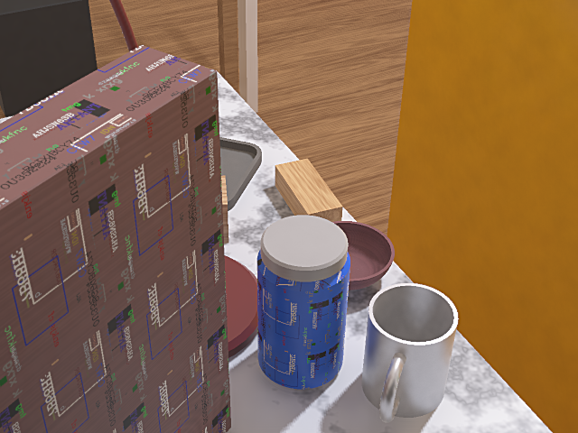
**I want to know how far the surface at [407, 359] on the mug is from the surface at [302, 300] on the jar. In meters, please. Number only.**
0.092

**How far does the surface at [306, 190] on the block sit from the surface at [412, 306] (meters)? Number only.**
0.225

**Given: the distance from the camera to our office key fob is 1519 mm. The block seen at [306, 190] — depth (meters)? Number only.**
0.896

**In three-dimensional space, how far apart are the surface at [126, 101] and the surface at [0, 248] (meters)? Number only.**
0.112

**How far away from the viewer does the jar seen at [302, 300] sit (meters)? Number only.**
0.651

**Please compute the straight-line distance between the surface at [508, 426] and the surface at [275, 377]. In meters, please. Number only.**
0.191

